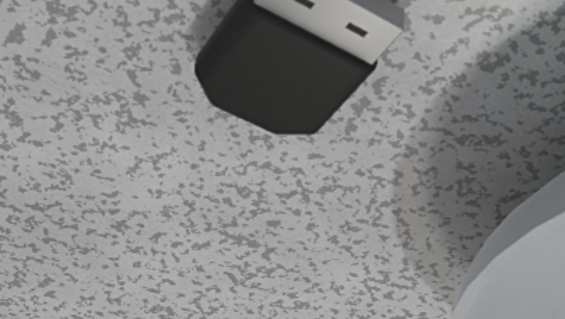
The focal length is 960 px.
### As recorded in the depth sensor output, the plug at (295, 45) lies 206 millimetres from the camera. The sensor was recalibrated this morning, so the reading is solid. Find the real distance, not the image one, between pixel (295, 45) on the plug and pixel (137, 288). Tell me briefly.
It comes to 126 millimetres.

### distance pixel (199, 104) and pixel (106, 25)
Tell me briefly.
30 millimetres

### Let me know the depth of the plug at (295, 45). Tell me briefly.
206 millimetres.

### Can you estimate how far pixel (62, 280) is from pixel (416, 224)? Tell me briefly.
I get 114 millimetres.

